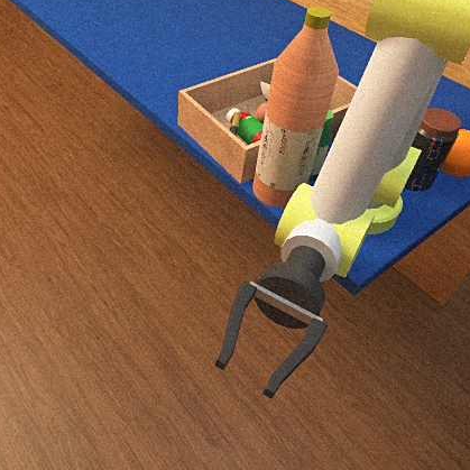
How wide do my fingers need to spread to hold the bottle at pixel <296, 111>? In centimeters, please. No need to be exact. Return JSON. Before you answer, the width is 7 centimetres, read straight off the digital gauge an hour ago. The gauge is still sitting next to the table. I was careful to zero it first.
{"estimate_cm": 7}

